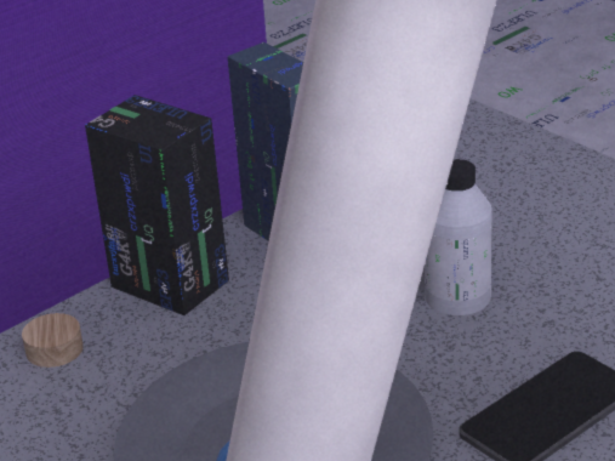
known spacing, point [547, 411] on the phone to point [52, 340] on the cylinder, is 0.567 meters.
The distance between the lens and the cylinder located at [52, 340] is 1.689 meters.
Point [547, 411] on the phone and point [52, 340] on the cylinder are 0.567 meters apart.
